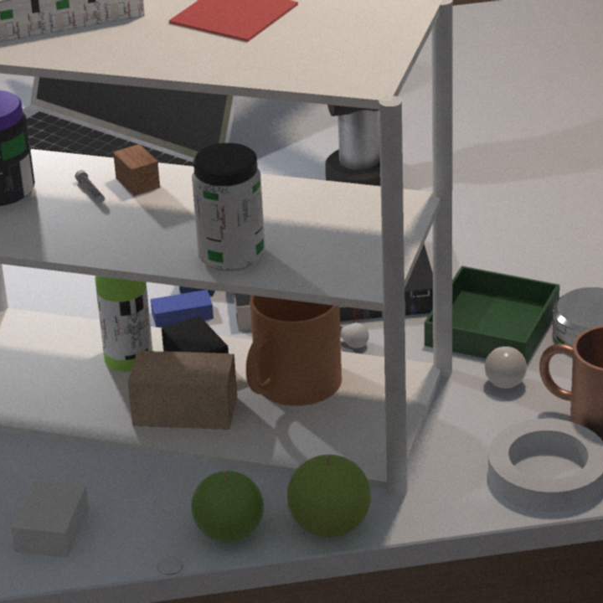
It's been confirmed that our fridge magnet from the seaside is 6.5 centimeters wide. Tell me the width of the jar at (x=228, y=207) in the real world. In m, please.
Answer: I'd put it at 0.06m.
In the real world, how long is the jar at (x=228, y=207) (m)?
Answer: 0.12m or so.
